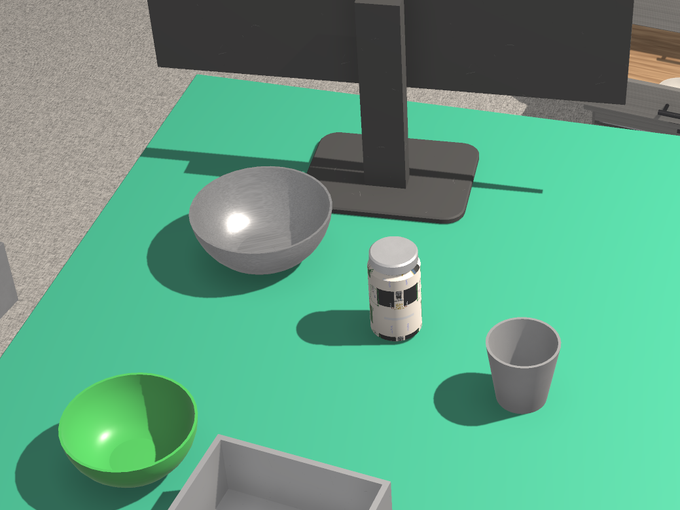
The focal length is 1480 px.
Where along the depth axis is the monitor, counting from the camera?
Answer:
About 180 cm
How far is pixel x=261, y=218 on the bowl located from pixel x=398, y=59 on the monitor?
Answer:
About 27 cm
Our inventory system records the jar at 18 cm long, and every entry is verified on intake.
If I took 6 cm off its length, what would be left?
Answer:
12 cm
